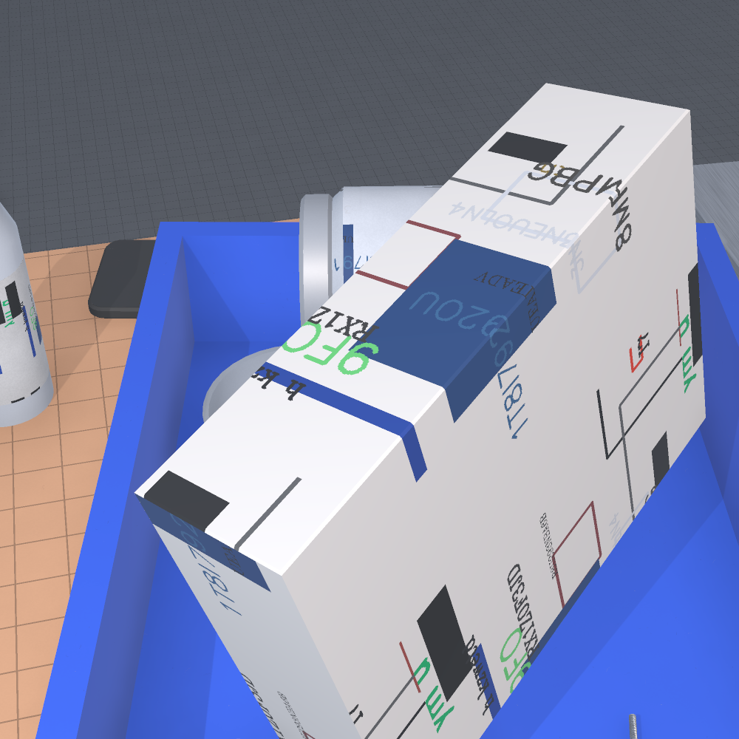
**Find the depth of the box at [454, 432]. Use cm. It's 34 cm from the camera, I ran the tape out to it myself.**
34 centimetres.

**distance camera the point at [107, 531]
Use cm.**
45 centimetres.

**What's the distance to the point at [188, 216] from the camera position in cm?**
224 centimetres.

